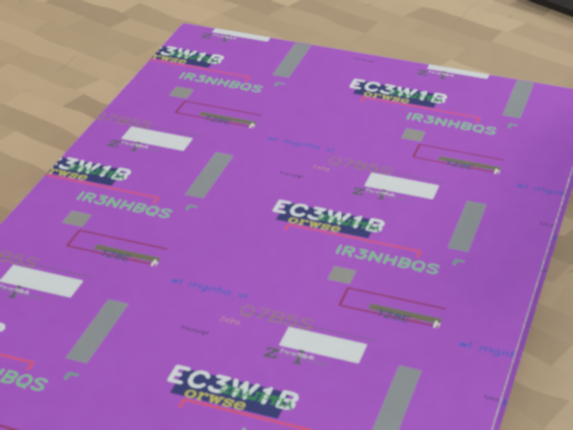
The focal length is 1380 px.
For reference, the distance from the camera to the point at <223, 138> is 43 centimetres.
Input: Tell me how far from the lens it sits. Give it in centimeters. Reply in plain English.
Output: The depth is 43 centimetres.
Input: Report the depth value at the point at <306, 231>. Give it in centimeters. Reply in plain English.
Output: The depth is 38.9 centimetres.
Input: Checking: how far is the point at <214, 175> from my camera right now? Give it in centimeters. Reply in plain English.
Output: The camera is 41.2 centimetres from the point at <214, 175>.
